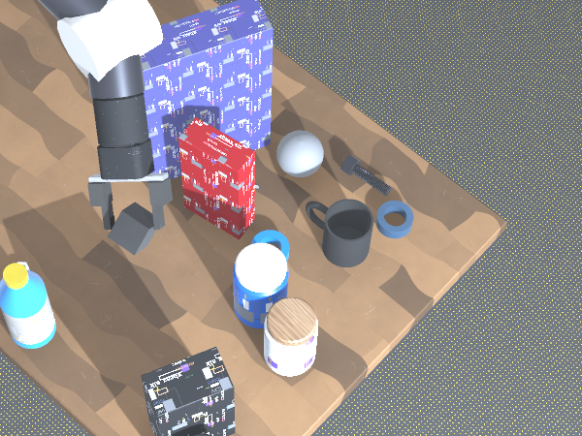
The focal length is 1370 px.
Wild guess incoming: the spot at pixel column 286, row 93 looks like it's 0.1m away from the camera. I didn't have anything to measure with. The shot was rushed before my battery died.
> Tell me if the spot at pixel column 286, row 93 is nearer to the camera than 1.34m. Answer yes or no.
no
